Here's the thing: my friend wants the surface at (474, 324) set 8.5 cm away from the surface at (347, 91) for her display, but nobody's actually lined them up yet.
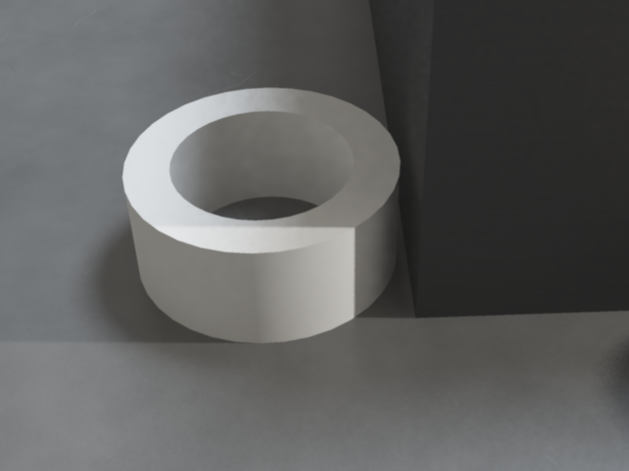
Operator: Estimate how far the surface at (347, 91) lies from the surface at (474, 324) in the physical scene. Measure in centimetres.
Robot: 18.2 cm
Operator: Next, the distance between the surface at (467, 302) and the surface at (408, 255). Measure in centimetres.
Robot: 3.8 cm
